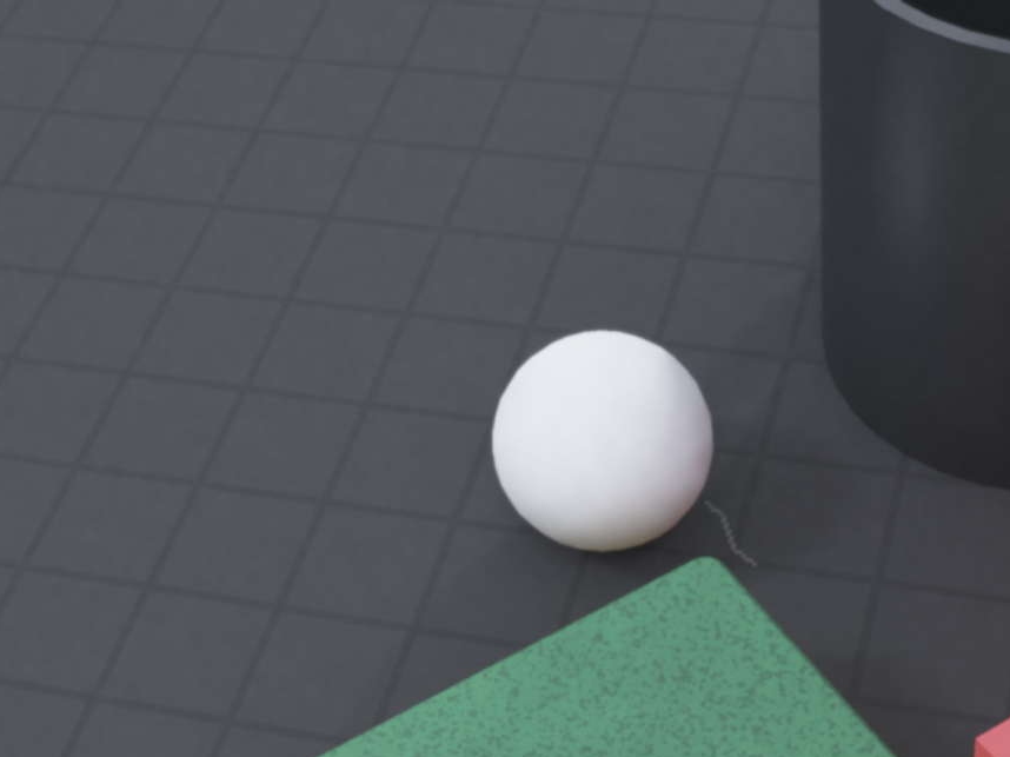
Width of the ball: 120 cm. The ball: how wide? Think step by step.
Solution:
120 cm can't be right, so I'll go by the picture.
Depth ≈ 39.9 cm
Edge pixels: (525, 364), (679, 518)
Size in the image = √((679 − 525)² + (518 − 364)²) = 218 px
Focal length ≈ 2240 px
Physical size = depth × size in the image / focal length = 39.9 × 218 / 2240 = 3.9 cm
